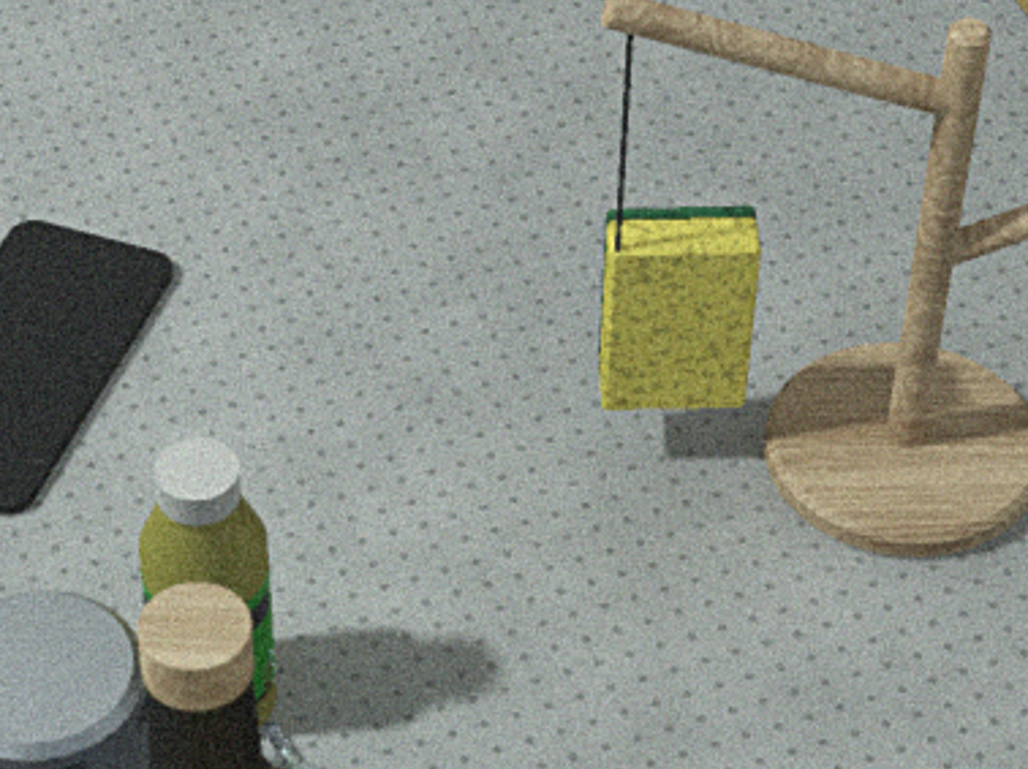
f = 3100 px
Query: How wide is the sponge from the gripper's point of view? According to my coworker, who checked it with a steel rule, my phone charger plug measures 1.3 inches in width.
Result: approx. 2.3 inches
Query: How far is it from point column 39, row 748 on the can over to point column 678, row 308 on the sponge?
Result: approx. 12.6 inches
